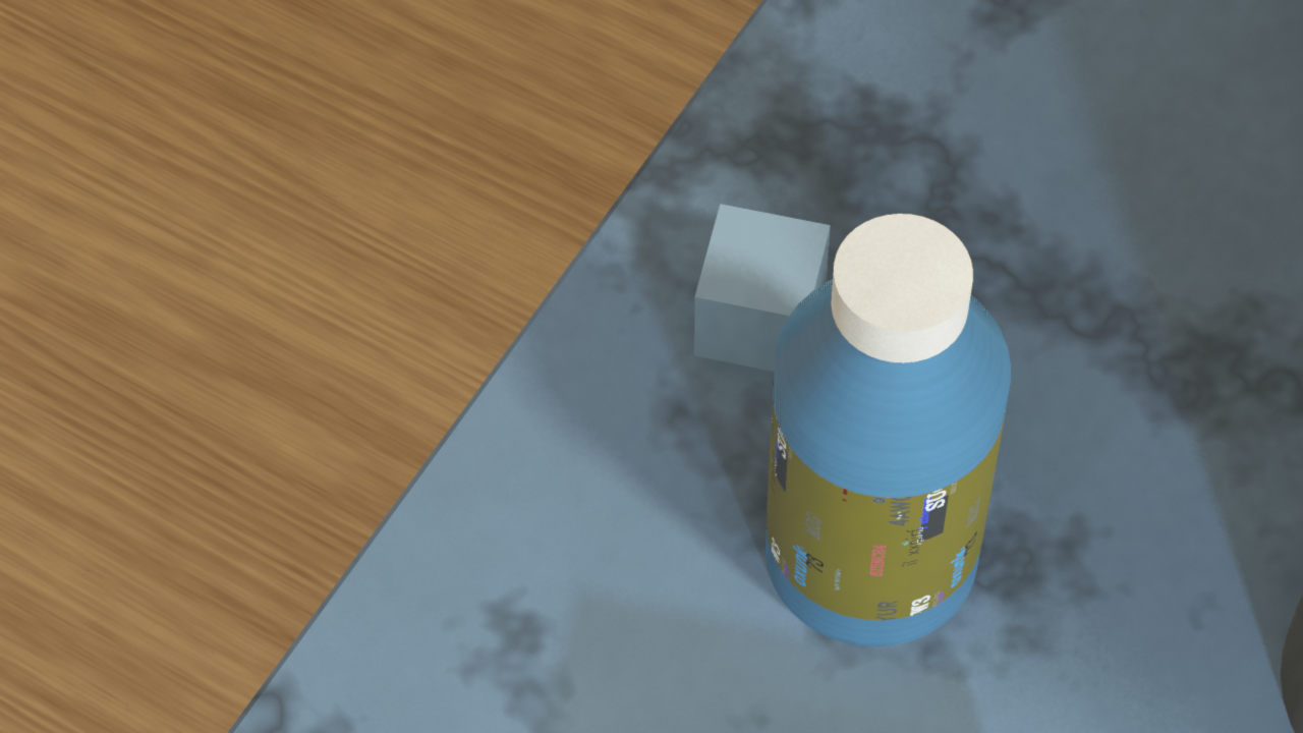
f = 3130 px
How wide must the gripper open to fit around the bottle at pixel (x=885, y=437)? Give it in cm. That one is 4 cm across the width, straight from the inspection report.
4 cm
